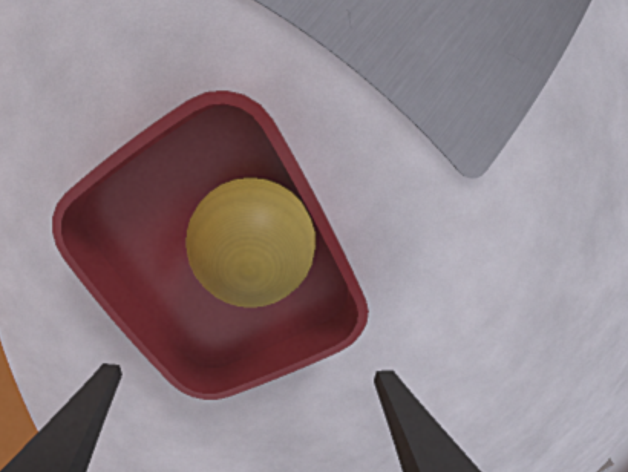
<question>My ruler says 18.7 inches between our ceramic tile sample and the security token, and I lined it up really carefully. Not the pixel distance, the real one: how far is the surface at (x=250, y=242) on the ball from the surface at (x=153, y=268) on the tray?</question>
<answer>About 2.6 inches.</answer>
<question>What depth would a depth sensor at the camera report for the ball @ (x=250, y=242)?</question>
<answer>About 3.5 inches.</answer>
